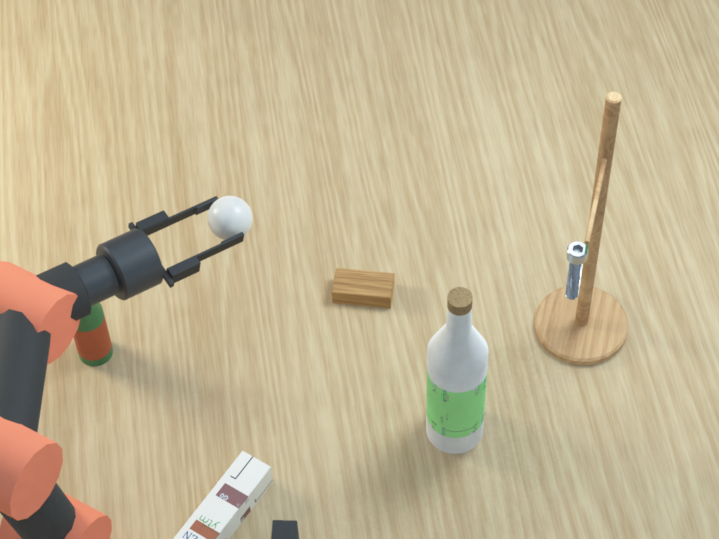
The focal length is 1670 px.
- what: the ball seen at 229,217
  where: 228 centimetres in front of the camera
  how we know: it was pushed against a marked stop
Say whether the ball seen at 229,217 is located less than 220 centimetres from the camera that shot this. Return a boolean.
false

